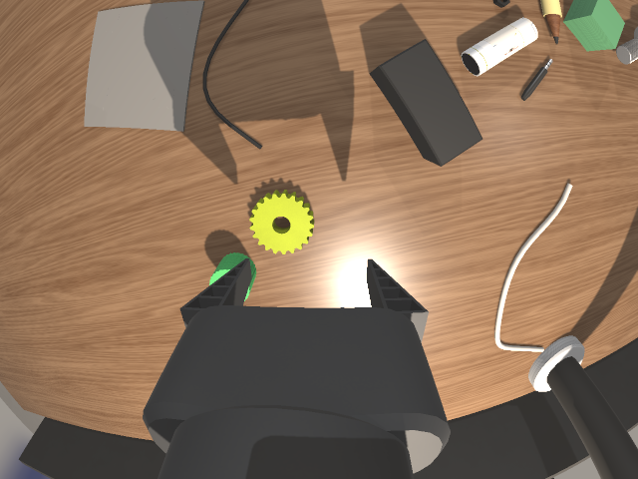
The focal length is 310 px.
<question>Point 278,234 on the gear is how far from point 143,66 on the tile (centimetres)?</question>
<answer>17.5</answer>
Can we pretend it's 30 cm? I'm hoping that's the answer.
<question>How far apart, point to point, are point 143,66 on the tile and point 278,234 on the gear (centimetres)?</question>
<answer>17.5</answer>
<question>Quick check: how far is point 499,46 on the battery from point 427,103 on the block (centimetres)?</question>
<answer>8.5</answer>
